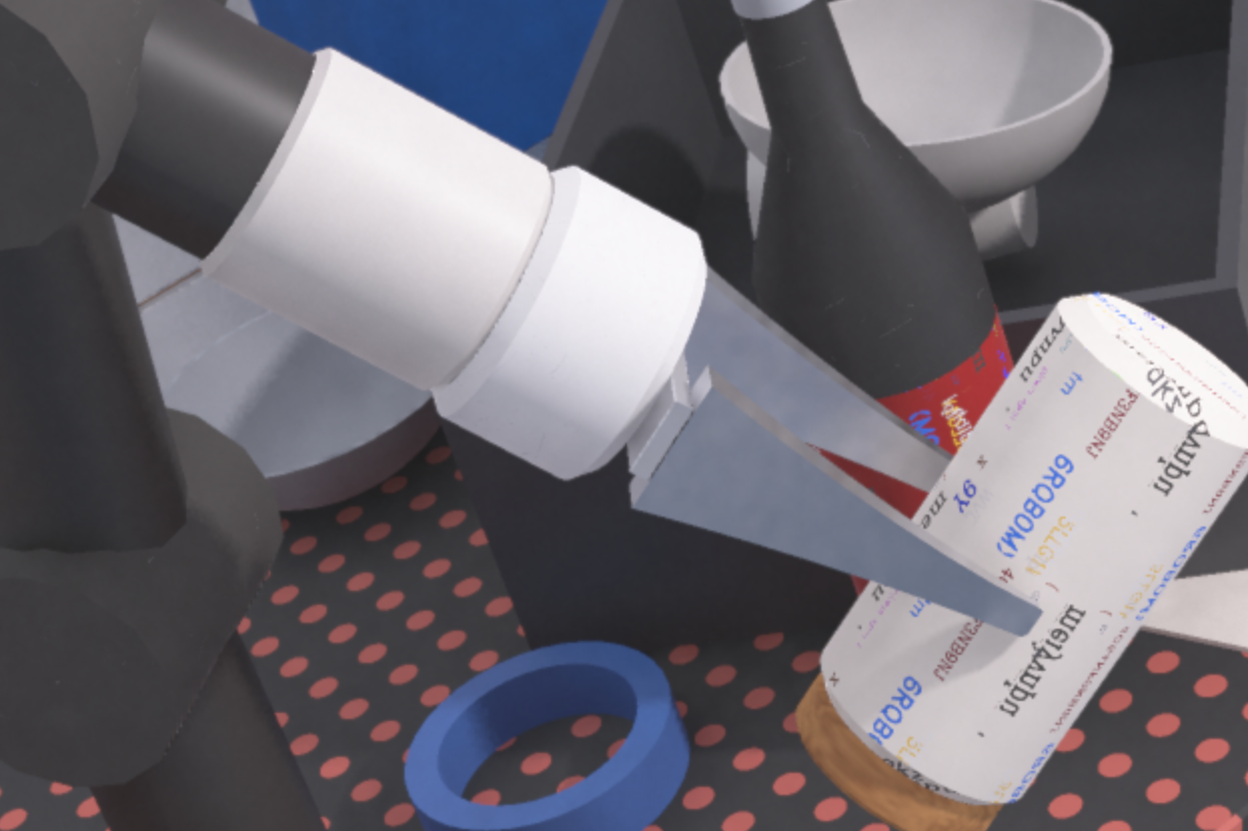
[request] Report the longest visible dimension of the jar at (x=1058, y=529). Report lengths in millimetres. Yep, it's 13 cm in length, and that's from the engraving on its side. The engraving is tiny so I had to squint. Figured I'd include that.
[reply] 130 millimetres
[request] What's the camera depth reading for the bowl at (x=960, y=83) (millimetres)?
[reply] Roughly 1126 millimetres
